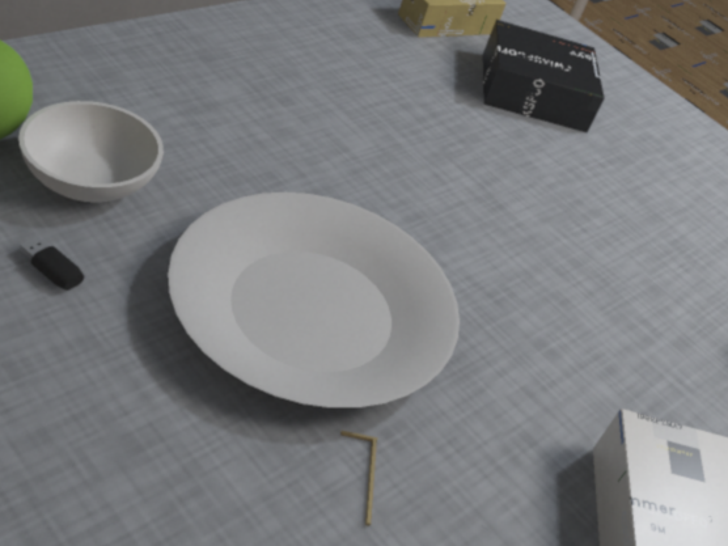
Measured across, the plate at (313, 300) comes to 17.2cm.
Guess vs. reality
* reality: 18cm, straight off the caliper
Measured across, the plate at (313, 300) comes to 18cm.
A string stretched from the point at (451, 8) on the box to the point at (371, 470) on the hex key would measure 51.3cm.
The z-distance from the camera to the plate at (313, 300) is 60.7cm.
